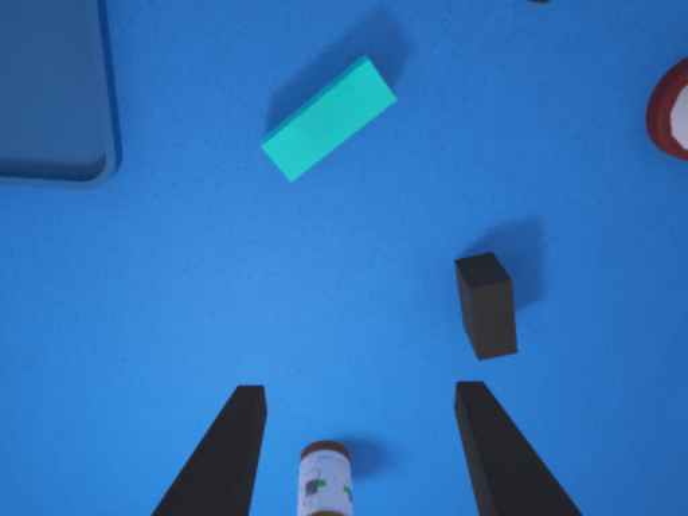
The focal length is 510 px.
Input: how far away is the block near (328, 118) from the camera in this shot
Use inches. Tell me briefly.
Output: Its depth is about 15.6 inches.
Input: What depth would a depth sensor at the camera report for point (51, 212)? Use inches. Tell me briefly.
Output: I'd say 18.1 inches.
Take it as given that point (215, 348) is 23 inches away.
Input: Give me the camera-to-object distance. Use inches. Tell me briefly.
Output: It's 23 inches, as stated.
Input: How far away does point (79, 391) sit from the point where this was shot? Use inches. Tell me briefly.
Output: Depth: 23.8 inches.
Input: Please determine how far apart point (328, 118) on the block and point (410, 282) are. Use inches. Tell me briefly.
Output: It comes to 8.2 inches.
